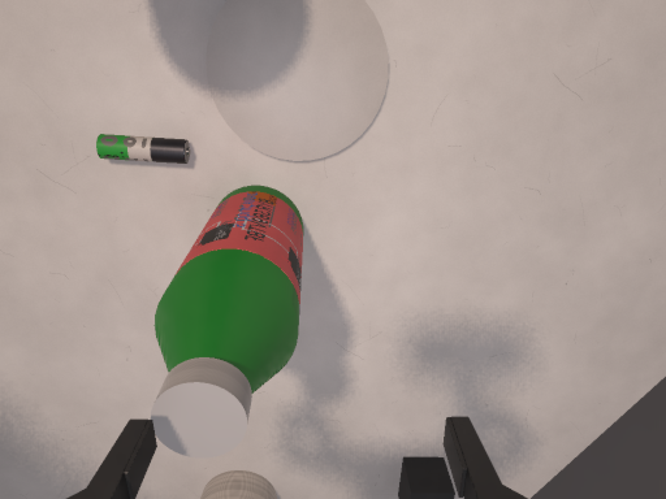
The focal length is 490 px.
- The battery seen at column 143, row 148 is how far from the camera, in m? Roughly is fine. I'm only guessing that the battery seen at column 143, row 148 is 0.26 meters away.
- 0.28 meters.
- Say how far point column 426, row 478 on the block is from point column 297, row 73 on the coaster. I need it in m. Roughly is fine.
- 0.31 meters.
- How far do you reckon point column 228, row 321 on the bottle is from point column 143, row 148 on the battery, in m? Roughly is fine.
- 0.15 meters.
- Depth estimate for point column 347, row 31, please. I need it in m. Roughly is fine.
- 0.27 meters.
